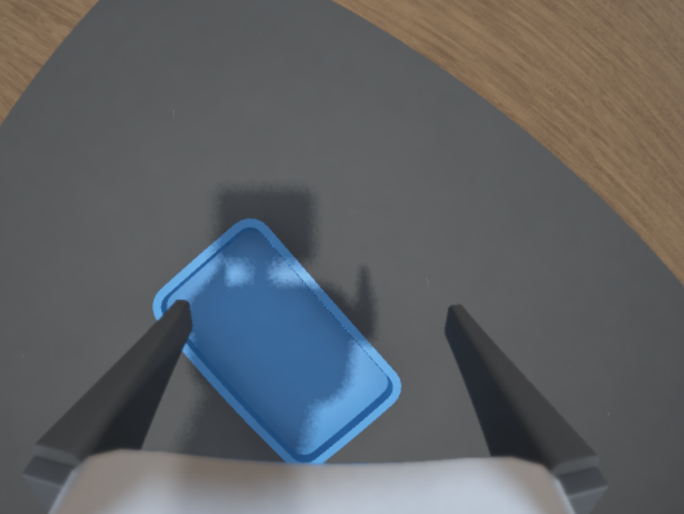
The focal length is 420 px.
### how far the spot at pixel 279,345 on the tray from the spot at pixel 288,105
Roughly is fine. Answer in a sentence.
The direct distance between the spot at pixel 279,345 on the tray and the spot at pixel 288,105 works out to 9 inches.

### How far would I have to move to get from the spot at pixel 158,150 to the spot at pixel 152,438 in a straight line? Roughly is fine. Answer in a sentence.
The direct distance between the spot at pixel 158,150 and the spot at pixel 152,438 works out to 11 inches.

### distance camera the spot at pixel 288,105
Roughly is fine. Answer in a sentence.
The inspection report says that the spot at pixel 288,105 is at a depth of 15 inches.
The camera sees the spot at pixel 288,105 at a depth of 15 inches.

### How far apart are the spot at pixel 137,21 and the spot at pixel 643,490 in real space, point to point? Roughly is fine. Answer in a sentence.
The segment joining the spot at pixel 137,21 and the spot at pixel 643,490 has a length of 34 inches.

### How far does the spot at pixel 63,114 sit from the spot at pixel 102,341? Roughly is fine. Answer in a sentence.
A straight line from the spot at pixel 102,341 to the spot at pixel 63,114 would be 9 inches long.

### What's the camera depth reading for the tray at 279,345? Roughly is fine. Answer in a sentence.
Seen from the camera, the tray at 279,345 lies at a depth of 14 inches.

